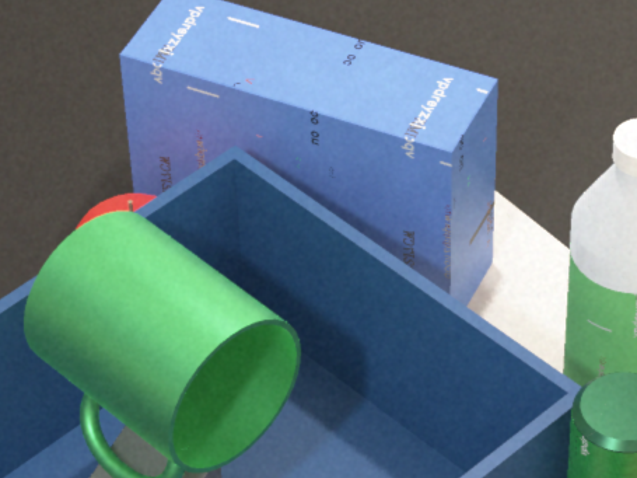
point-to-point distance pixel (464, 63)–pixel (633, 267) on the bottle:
0.35 m
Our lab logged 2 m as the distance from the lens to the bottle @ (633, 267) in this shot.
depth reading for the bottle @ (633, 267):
2 m
